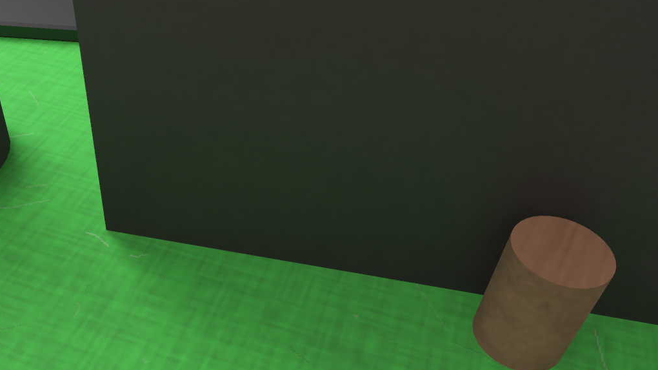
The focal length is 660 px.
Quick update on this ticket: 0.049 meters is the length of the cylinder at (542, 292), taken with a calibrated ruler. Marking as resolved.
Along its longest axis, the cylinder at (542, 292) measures 0.049 meters.
